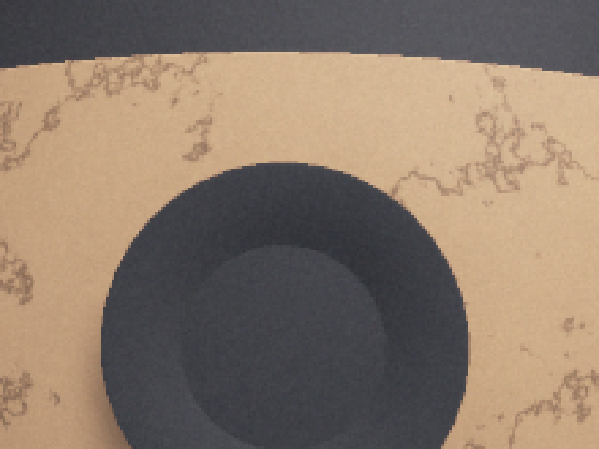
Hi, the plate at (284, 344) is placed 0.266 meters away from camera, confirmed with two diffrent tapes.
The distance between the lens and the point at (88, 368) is 0.274 meters.
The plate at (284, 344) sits 0.266 meters from the camera.
